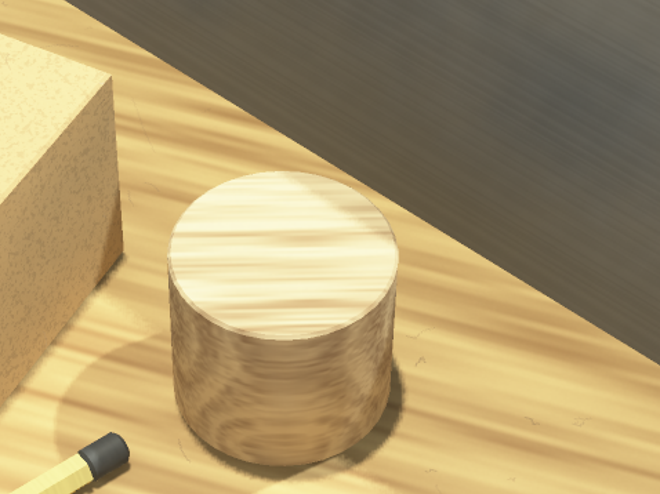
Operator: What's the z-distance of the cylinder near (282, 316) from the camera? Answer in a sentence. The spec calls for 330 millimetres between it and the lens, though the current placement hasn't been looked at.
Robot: The depth at the cylinder near (282, 316) is 452 millimetres.
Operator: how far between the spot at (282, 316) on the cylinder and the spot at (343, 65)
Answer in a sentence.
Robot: The vector from the spot at (282, 316) on the cylinder to the spot at (343, 65) has a length of 89 millimetres.
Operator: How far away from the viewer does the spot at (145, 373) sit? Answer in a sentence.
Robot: The depth of the spot at (145, 373) is 498 millimetres.
